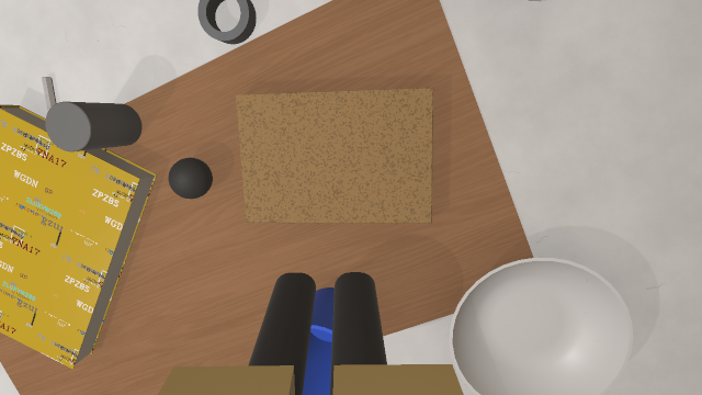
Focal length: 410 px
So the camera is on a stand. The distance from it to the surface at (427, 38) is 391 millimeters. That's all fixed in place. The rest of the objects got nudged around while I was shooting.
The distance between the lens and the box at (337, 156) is 401 millimeters.
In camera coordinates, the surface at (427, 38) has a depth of 391 millimeters.
